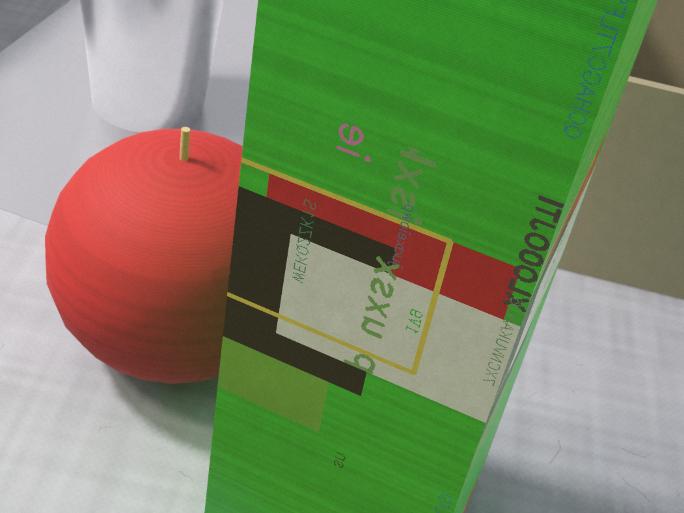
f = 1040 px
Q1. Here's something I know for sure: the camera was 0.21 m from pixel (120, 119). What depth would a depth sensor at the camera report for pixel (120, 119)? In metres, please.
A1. 0.21 m

